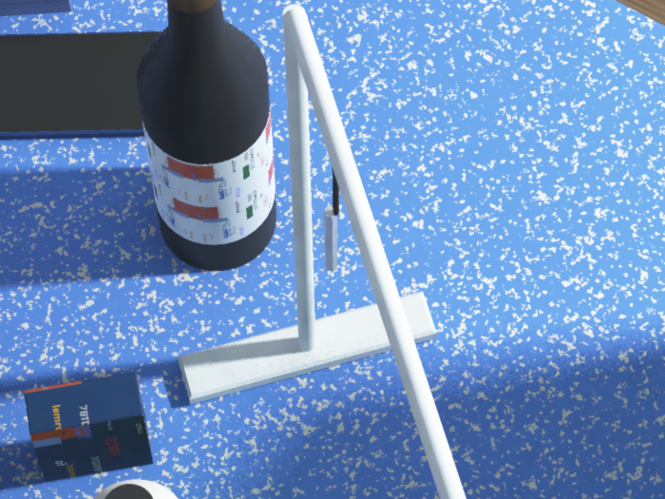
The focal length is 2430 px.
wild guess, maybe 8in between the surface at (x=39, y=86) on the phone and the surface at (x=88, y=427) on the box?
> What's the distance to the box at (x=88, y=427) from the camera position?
About 56in
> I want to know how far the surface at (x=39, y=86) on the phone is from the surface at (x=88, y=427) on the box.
About 11in
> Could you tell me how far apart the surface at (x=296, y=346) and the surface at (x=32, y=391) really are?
About 7in
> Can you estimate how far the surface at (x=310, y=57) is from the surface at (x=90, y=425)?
About 14in
